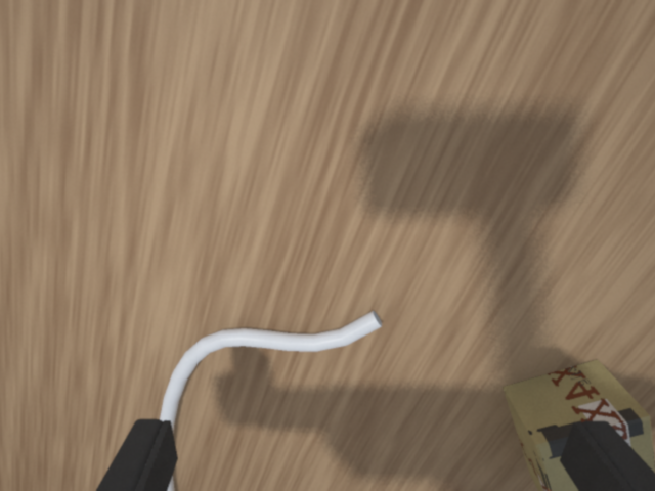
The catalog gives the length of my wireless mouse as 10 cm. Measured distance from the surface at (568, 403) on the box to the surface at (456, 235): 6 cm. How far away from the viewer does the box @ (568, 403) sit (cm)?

11.7 cm

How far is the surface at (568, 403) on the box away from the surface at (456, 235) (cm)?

6 cm

